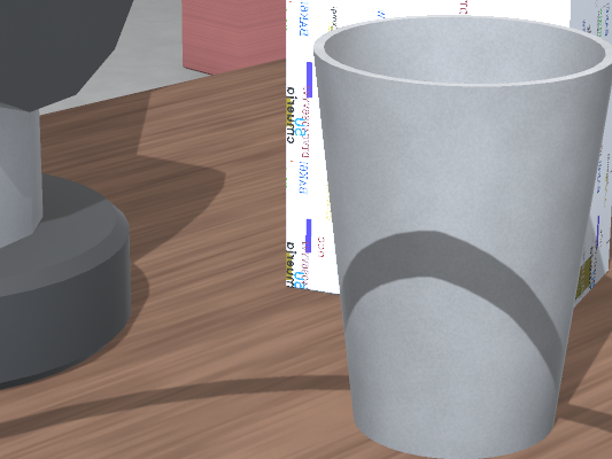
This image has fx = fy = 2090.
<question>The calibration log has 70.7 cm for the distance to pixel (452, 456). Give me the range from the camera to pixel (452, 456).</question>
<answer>70.7 cm</answer>
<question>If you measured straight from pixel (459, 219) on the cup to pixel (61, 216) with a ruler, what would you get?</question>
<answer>20.8 cm</answer>
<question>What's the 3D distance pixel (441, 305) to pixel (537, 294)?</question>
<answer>3.3 cm</answer>
